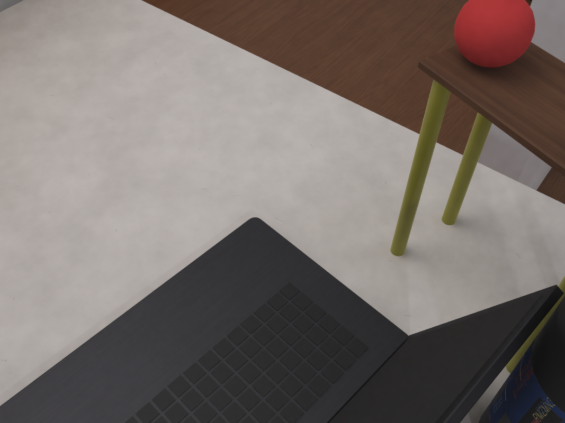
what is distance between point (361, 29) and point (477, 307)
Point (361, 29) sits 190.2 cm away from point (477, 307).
190.2 cm

